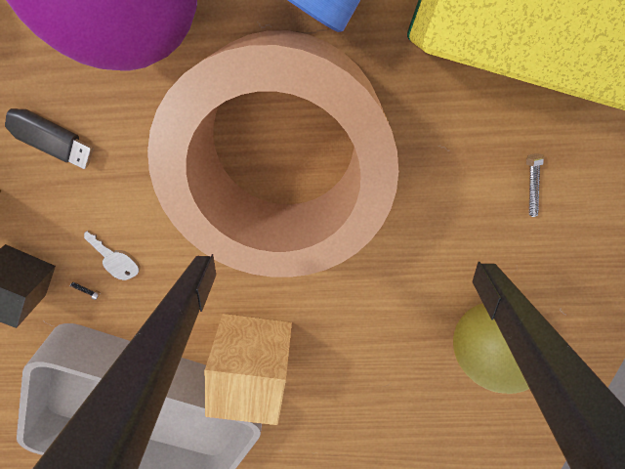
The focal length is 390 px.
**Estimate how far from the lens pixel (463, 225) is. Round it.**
23 cm

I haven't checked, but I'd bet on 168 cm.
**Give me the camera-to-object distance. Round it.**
23 cm

